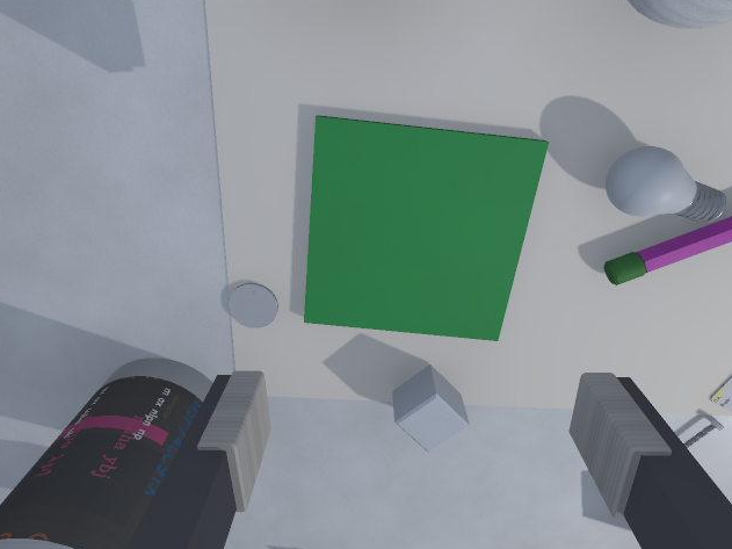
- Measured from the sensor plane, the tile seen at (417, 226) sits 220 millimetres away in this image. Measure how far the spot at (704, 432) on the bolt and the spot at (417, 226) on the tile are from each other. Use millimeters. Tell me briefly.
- Straight line: 213 millimetres.
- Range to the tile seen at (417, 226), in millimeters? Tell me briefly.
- From what you told me, 220 millimetres.
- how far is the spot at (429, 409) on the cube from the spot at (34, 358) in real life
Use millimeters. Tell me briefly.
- 221 millimetres
